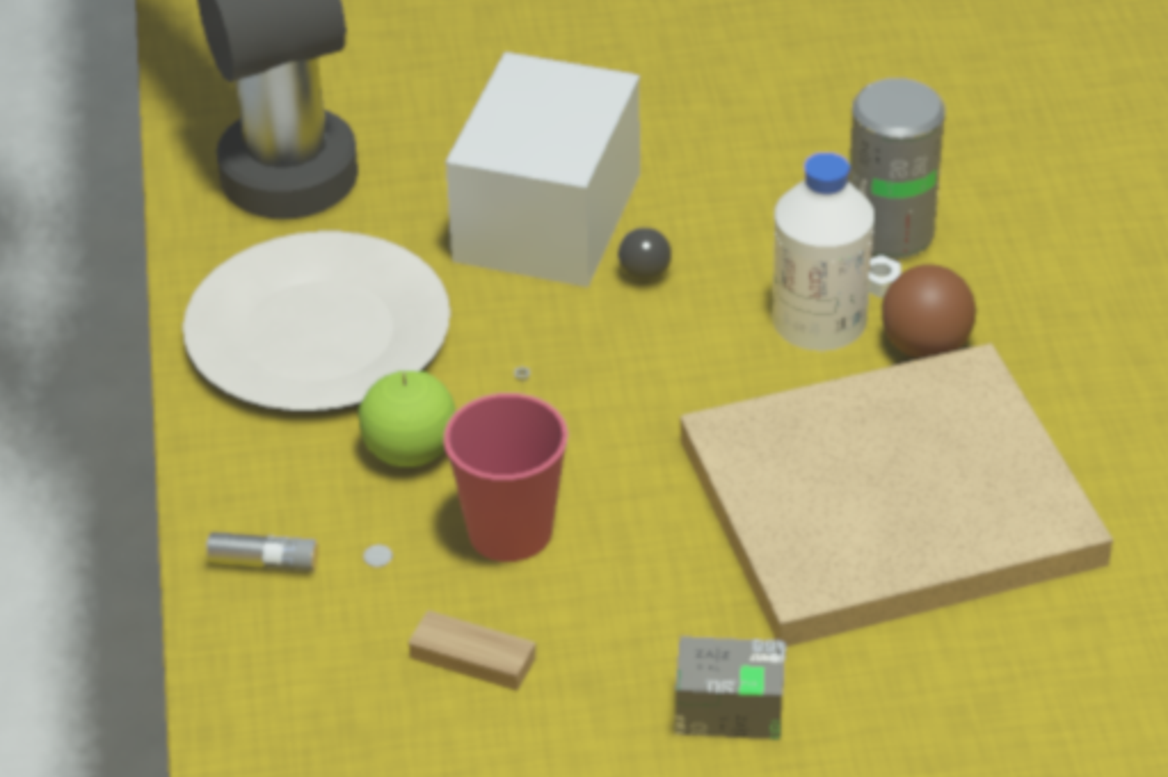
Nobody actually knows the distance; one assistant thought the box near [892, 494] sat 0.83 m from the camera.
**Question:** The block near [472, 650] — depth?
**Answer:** 1.79 m

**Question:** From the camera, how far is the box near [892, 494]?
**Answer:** 1.87 m

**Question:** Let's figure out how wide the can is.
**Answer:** 0.06 m

